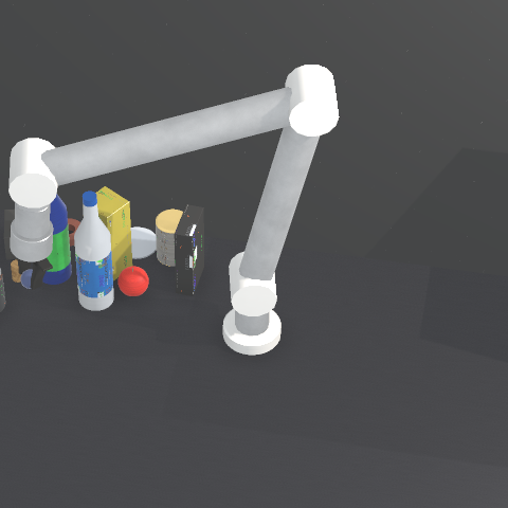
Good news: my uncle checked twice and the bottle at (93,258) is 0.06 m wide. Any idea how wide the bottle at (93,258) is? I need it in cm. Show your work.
Physical size ≈ 6.0 cm (given)
Answer: 6.0 cm
